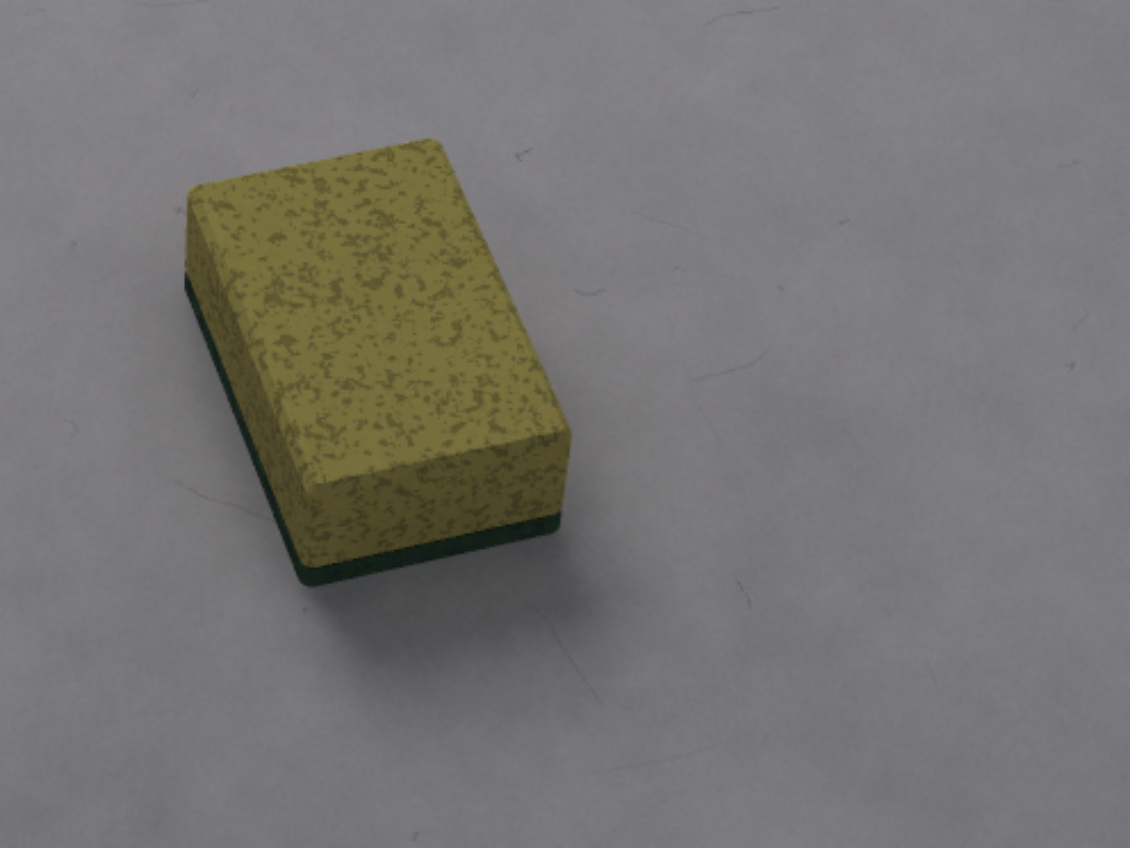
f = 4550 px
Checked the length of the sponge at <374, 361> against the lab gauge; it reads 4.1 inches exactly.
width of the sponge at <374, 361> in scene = 2.8 inches
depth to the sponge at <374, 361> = 41.7 inches
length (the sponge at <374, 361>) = 4.1 inches
